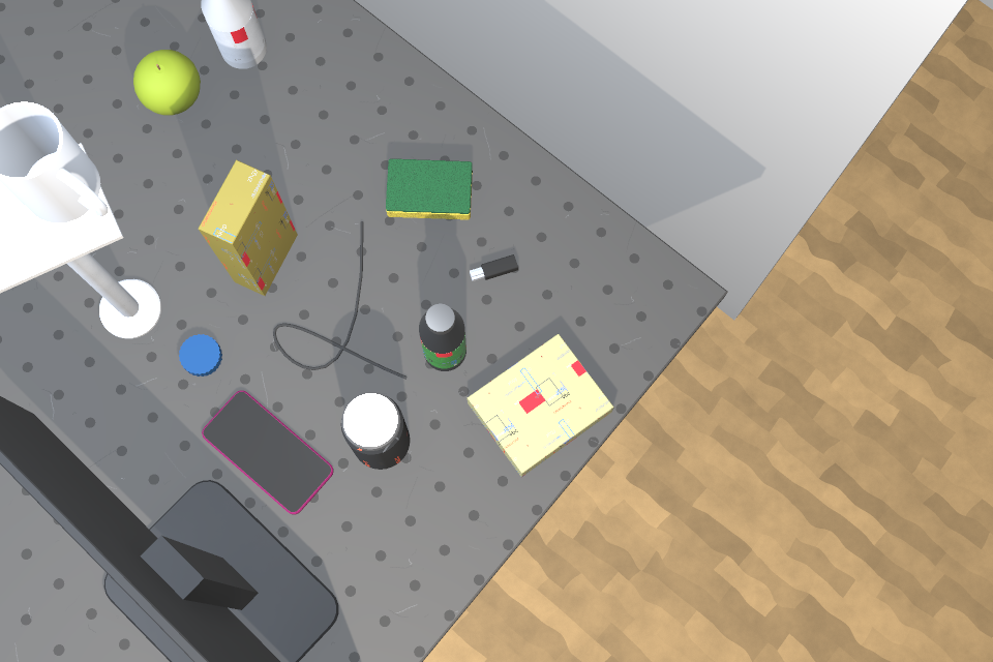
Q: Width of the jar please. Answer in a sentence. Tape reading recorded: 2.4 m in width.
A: I think there's been a mix-up: it looks like 2.4 in, not 2.4 m.
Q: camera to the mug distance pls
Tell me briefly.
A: Roughly 45.2 in from the viewpoint.
